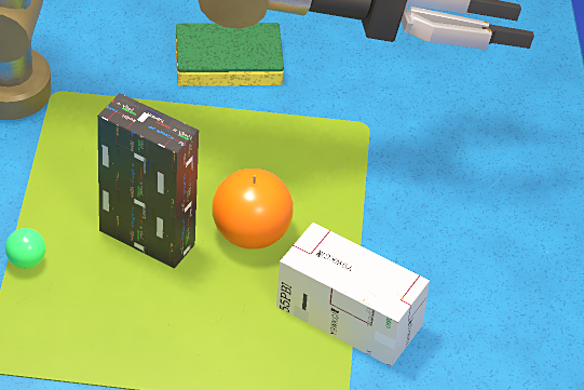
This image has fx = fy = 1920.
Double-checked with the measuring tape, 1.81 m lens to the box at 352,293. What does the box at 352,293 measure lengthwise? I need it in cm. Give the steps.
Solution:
Depth = 181.0 cm (your figure)
Edge pixels: (283, 257), (419, 328)
Apparent span = sqrt((419 - 283)**2 + (328 - 257)**2) = 153 px
Physical span = depth * apparent span / focal length = 181.0 * 153 / 1920 = 14.4 cm
